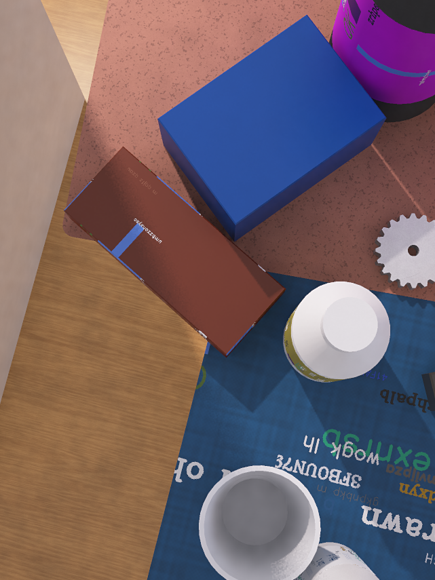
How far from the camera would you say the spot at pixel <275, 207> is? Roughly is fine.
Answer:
Somewhere near 0.62 m.
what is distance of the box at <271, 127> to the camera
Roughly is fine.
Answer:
The box at <271, 127> sits about 0.59 m away.
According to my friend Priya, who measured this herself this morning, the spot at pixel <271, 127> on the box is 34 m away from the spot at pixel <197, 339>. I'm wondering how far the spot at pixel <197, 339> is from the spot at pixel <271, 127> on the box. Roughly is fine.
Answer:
That 34 m doesn't fit this picture. I'd estimate 0.8 m.
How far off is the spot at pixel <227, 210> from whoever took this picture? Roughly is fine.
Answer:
Close to 0.58 m.
